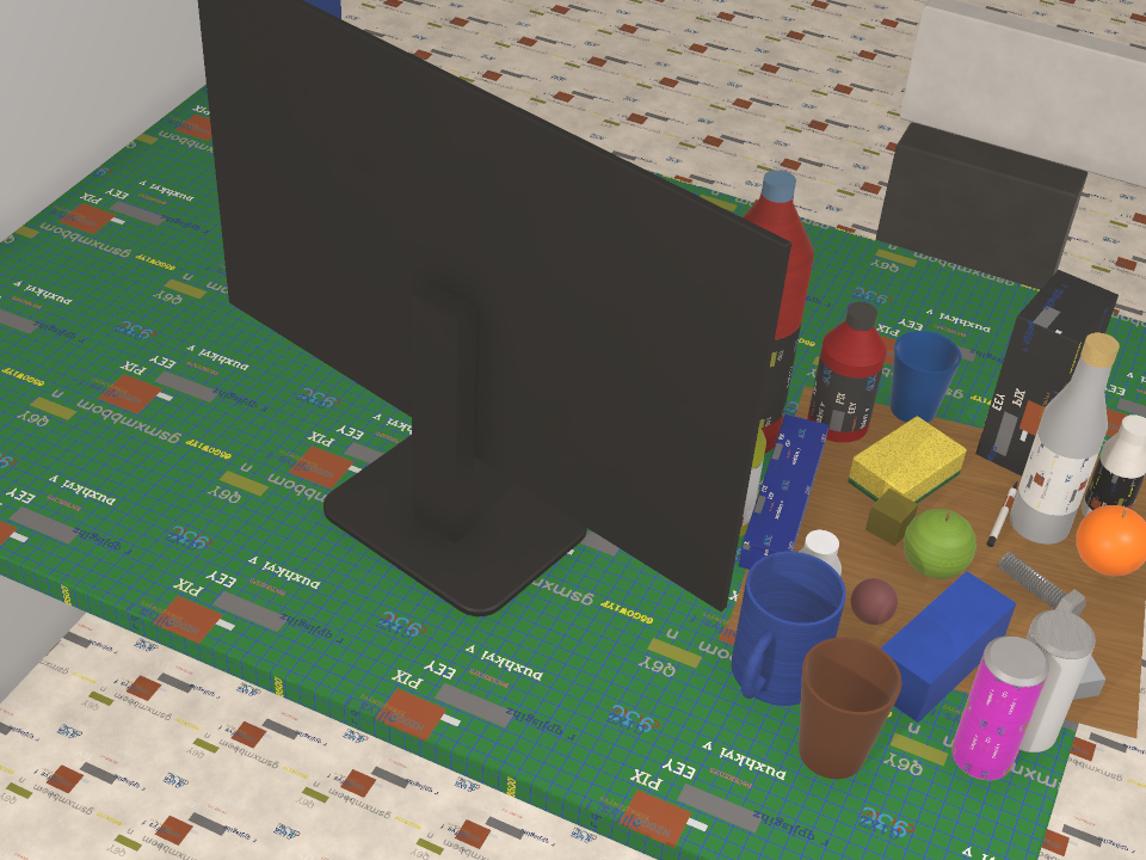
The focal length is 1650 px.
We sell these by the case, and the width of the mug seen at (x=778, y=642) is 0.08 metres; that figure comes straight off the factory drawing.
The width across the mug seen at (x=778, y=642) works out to 0.08 metres.
